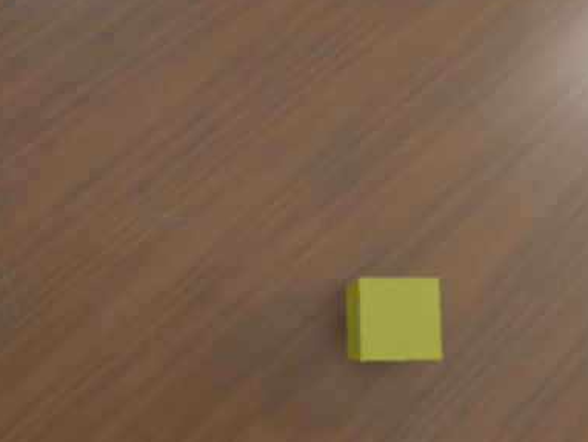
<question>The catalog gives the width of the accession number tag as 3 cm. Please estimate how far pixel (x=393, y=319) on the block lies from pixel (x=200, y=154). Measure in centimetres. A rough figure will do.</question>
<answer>13 cm.</answer>
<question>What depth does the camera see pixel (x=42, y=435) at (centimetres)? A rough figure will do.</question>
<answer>26 cm.</answer>
